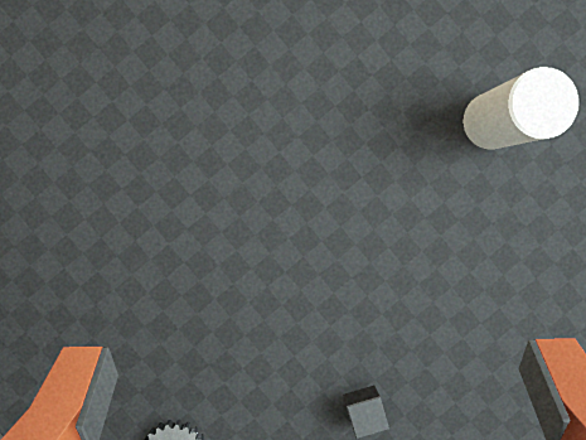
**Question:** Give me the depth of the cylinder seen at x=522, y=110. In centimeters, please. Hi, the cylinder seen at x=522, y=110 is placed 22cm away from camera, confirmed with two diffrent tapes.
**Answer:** 22

